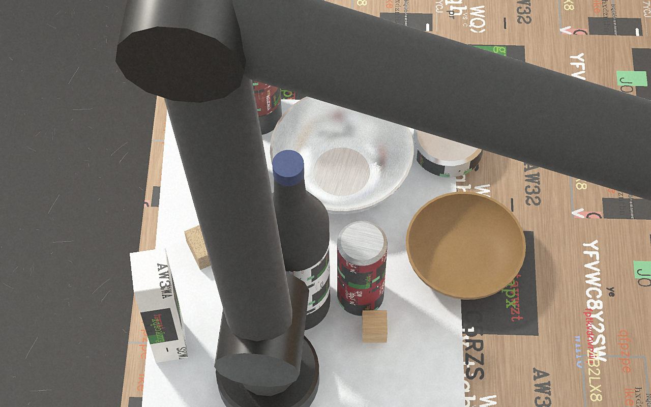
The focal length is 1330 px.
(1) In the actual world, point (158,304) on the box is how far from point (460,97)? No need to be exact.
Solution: Around 57 cm.
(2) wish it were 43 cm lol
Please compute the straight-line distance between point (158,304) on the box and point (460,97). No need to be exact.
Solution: Around 57 cm.
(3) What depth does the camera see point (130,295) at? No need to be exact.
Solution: Around 232 cm.
